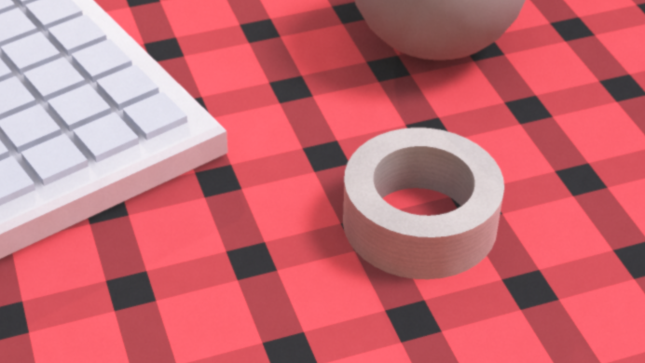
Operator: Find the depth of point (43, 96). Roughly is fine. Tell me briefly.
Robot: Estimated at 39 cm.
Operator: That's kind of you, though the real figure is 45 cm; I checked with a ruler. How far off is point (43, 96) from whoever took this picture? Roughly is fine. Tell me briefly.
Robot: The camera is 45 cm from point (43, 96).
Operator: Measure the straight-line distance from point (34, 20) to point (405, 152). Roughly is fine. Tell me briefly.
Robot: Straight line: 18 cm.
